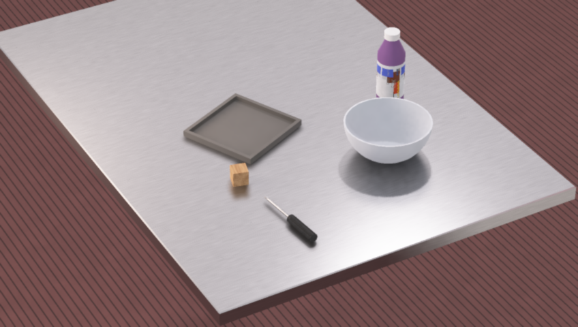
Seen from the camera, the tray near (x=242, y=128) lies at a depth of 3.49m.
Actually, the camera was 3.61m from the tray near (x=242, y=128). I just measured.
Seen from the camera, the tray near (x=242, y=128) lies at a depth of 3.61m.
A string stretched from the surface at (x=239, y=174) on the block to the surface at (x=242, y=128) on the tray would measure 0.19m.
